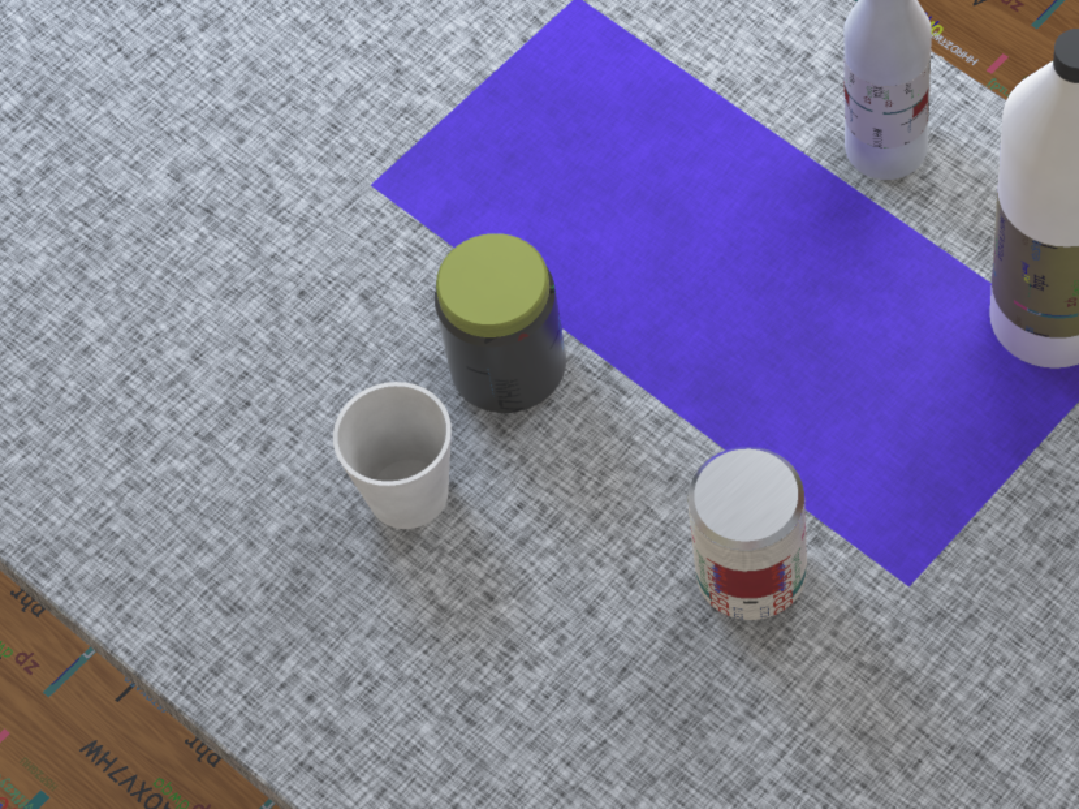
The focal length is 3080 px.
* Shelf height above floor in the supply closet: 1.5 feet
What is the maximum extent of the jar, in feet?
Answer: 0.4 feet
